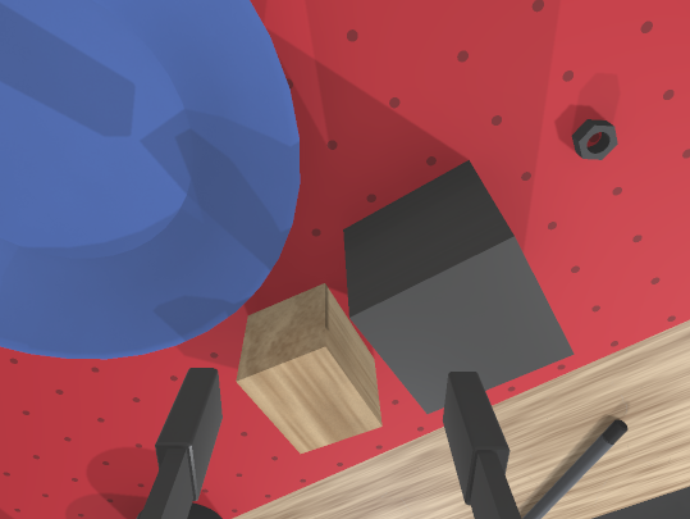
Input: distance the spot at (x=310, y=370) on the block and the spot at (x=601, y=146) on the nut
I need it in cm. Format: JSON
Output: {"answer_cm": 13.9}
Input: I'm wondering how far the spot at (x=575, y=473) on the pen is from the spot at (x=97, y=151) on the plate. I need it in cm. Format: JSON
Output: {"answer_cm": 30.5}
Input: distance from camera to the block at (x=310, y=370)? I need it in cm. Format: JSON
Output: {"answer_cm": 20.4}
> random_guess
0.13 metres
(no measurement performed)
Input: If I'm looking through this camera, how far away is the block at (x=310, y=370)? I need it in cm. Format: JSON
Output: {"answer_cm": 20.4}
